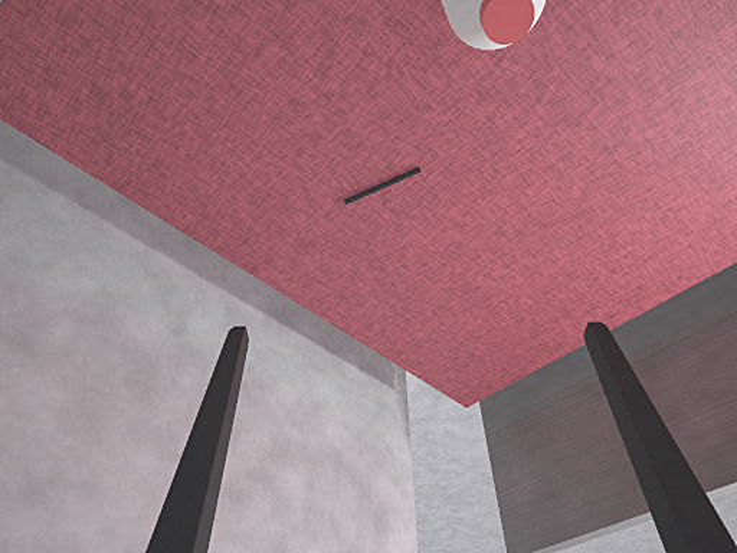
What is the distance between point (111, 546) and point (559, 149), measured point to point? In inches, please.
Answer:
21.8
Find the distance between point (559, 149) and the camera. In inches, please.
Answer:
20.3
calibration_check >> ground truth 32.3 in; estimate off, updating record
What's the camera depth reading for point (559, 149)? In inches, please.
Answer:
32.3
